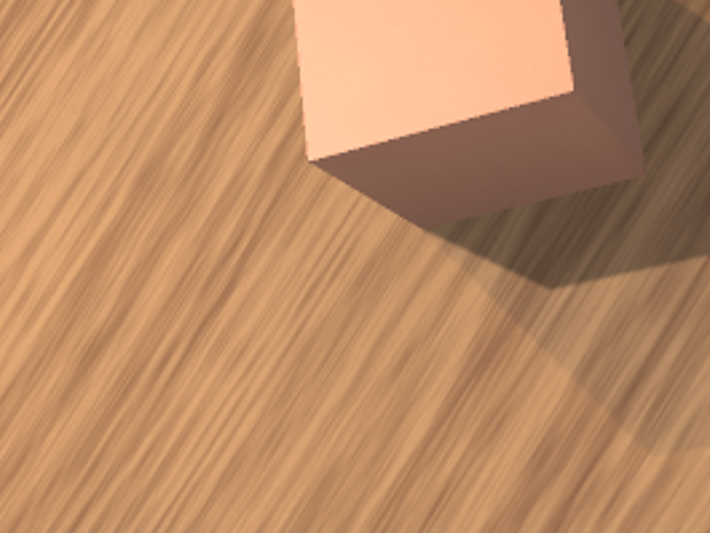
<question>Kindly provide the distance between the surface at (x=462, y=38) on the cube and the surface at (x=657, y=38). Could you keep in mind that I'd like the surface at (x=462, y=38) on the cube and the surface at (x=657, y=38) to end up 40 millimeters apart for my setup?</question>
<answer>It comes to 48 millimeters.</answer>
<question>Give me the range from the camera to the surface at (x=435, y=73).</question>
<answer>It's roughly 182 millimeters from the lens.</answer>
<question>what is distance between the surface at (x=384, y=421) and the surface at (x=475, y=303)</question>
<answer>They're about 26 millimeters apart.</answer>
